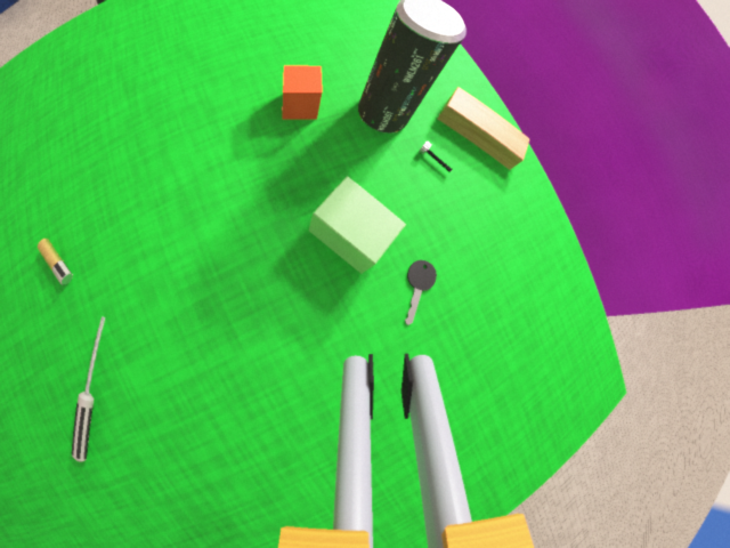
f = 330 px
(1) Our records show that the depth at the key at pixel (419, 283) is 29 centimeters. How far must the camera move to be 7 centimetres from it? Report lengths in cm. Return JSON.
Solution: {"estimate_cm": 22}
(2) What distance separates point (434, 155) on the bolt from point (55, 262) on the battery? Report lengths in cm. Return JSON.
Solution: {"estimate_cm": 37.3}
